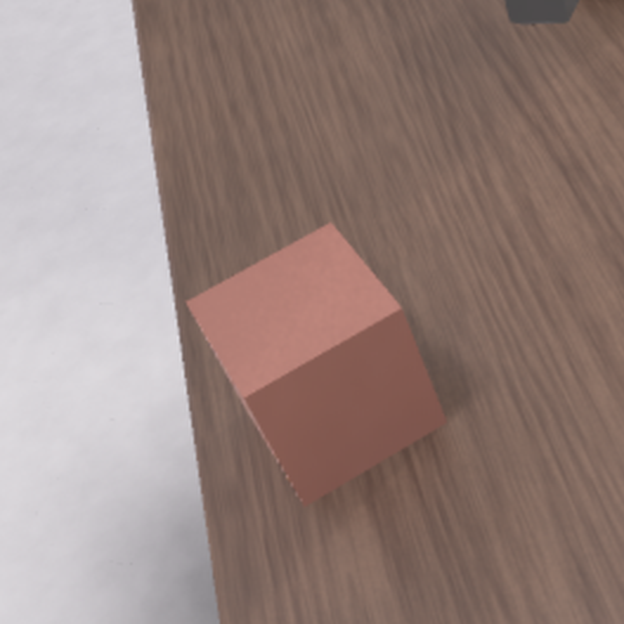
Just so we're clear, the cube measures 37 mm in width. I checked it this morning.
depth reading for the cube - 255 mm
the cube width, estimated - 37 mm
